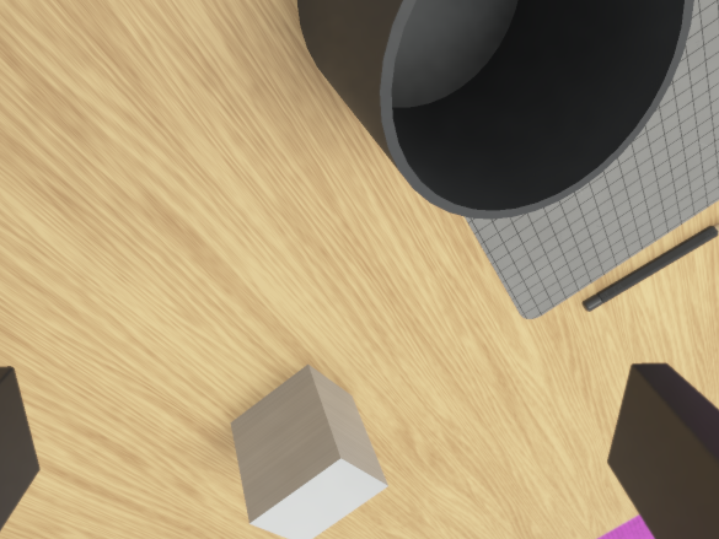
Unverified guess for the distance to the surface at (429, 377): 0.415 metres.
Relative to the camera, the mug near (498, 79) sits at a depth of 0.23 metres.
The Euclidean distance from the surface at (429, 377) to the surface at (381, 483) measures 0.083 metres.
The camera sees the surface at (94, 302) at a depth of 0.254 metres.
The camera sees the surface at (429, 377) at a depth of 0.361 metres.
